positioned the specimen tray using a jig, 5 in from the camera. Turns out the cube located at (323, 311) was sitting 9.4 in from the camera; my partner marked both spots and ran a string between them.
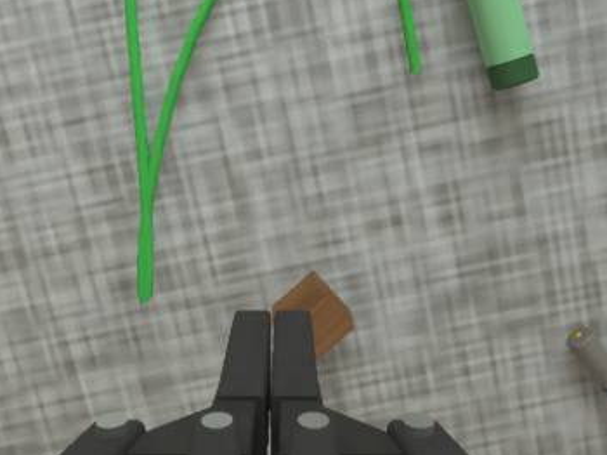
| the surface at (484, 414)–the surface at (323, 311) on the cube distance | 3.4 in |
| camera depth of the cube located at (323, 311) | 9.4 in |
